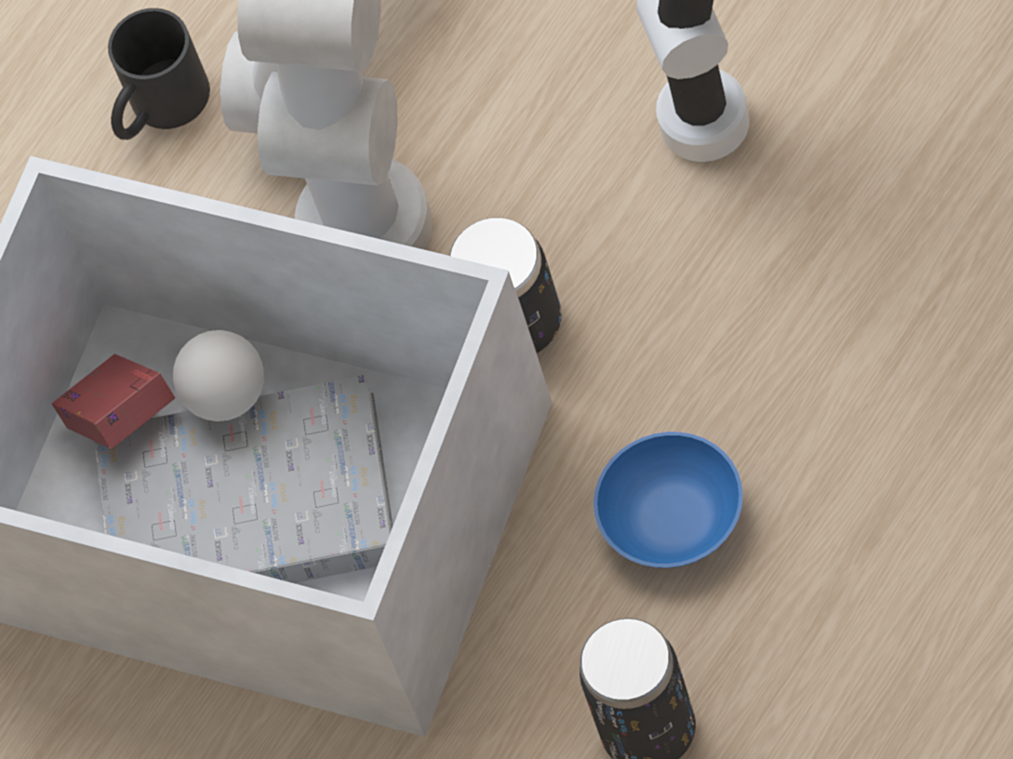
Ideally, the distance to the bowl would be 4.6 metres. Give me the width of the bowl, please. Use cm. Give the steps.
Distance ~ 358.7 cm
Edges: (617, 550), (719, 448)
Size in the image = sqrt((719 - 617)**2 + (550 - 448)**2) = 144 px
Focal length ~ 4610 px
Real size = distance * size in the image / focal length = 358.7 * 144 / 4610 = 11.2 cm
